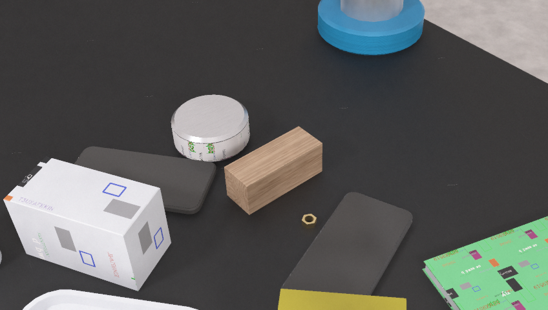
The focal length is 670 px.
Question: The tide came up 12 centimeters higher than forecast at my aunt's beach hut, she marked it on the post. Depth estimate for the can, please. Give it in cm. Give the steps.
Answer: Actual size: about 8.3 cm
Edge pixels: (172, 128), (249, 128)
Size in the image = 249 - 172 = 77 px
Depth = focal length * actual size / size in the image = 670 * 8.3 / 77 = 72.2 cm
